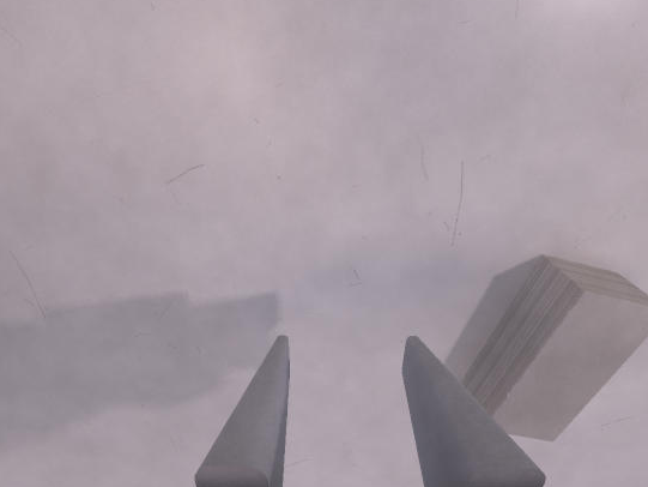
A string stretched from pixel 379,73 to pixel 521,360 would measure 0.15 m.
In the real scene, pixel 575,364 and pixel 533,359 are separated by 0.02 m, point to point.
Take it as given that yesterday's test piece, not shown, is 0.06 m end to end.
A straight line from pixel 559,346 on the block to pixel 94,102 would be 0.22 m long.
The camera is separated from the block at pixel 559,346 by 0.17 m.
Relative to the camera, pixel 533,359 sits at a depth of 0.17 m.
